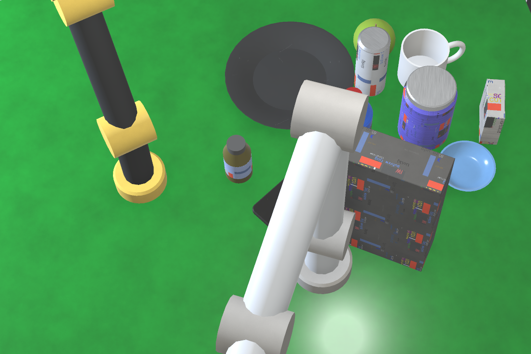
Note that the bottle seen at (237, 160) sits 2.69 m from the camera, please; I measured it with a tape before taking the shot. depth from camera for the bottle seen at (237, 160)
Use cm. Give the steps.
Distance ≈ 269.0 cm (given)
There's nothing to calculate: the depth is 269.0 cm.
